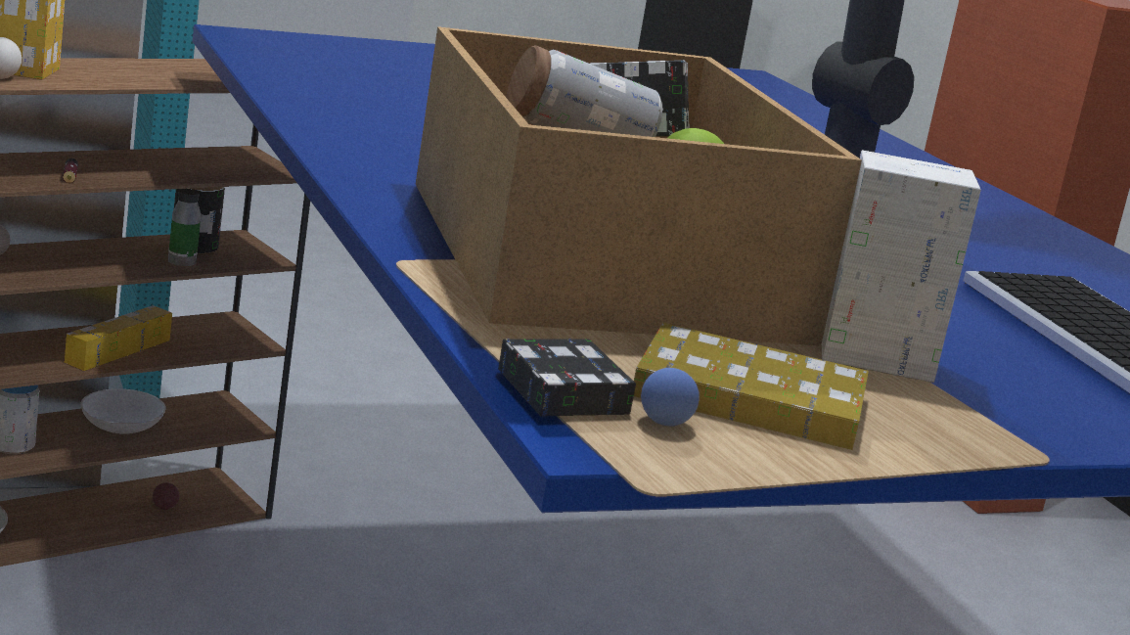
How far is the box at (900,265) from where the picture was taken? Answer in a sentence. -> That's 1.374 meters.
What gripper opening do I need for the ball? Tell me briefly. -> 0.042 meters, roughly.
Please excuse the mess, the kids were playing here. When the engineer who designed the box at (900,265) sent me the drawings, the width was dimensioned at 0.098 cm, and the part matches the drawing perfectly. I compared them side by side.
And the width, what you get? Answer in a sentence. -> I think there's been a mix-up: it looks like 0.098 meters, not 0.098 cm.
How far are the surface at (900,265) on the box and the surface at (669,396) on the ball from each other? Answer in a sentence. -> They're about 0.29 meters apart.
